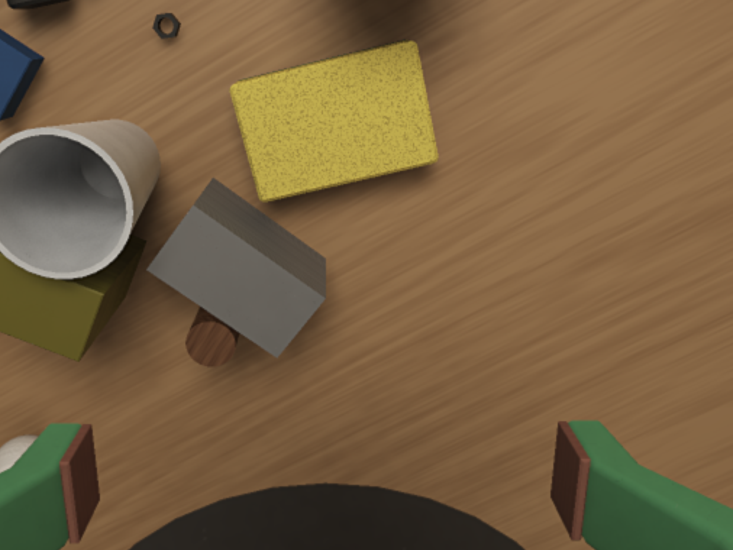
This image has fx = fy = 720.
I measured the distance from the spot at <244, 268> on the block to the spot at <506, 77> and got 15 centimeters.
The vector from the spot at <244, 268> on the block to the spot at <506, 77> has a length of 15 centimeters.
